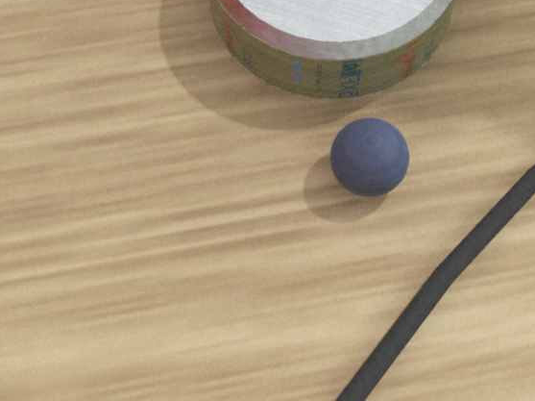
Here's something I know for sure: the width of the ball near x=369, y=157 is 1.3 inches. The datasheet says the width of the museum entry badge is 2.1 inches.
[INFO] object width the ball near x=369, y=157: 1.3 inches.
